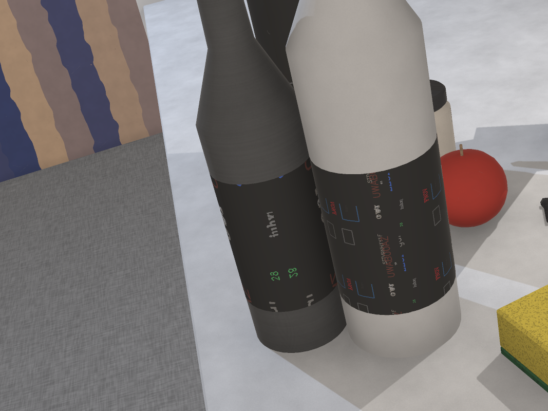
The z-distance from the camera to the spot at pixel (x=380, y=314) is 58.5 cm.
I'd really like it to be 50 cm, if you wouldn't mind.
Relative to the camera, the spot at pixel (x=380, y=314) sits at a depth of 58.5 cm.
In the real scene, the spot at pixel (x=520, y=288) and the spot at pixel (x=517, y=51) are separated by 50 cm, point to point.
